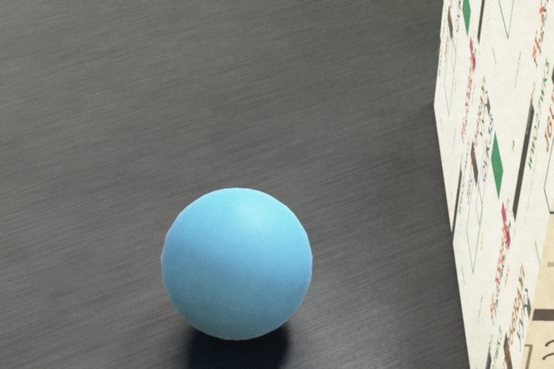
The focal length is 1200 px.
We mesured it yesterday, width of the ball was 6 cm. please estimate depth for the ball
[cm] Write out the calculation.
Real span ≈ 6.0 cm (your figure)
Edge pixels: (162, 269), (311, 258)
Apparent span = √((311 - 162)² + (269 - 258)²) = 149 px
Distance from the camera = focal length · real span / apparent span = 1200 · 6.0 / 149 = 48.3 cm
